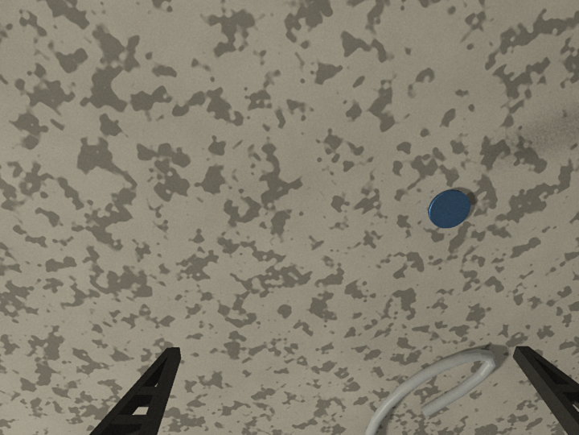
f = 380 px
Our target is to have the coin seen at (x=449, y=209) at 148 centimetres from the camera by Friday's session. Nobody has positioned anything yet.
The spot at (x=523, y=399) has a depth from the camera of 23.8 centimetres.
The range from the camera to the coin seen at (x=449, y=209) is 17.8 centimetres.
